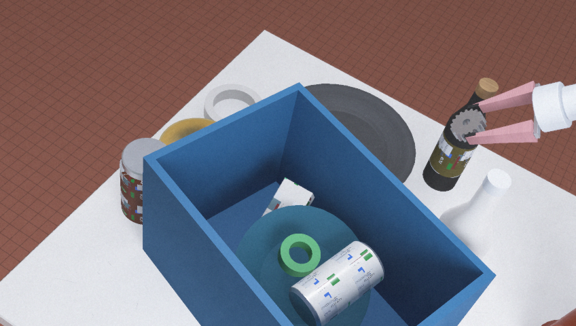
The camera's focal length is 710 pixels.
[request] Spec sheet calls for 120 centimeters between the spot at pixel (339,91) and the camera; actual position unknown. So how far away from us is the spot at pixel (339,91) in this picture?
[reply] Around 132.1 centimeters.
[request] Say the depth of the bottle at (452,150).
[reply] I'd say 115 centimeters.
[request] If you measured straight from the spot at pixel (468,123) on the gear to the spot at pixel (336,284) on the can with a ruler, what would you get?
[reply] It comes to 31.5 centimeters.
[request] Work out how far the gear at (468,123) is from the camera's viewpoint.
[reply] I'd say 104.7 centimeters.
